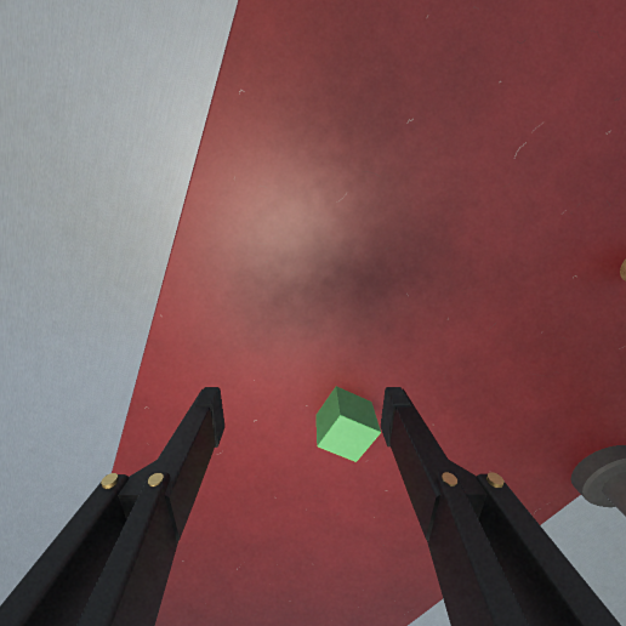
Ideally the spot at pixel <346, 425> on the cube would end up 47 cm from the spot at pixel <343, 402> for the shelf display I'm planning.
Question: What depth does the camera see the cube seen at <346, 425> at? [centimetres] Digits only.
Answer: 27.4

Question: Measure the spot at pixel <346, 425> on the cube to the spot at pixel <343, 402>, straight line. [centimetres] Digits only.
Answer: 2.5

